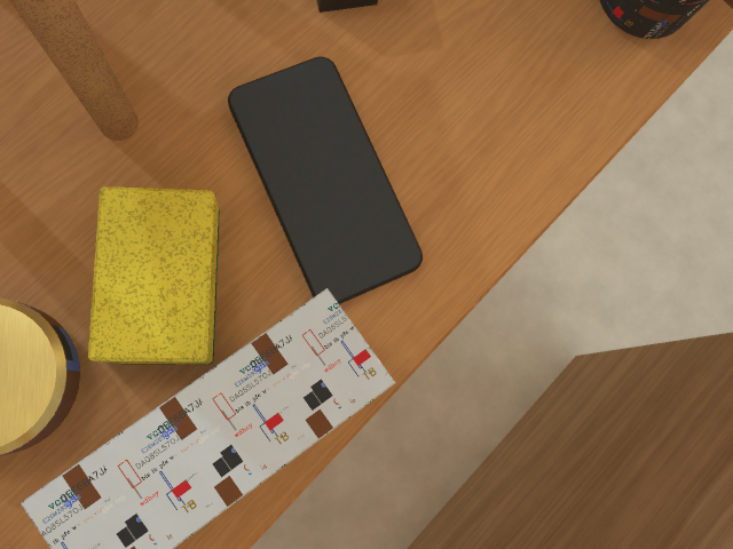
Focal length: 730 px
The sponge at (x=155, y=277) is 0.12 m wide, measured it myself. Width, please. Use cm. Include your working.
Actual span ≈ 12.0 cm (as stated)
So the width is 12.0 cm.
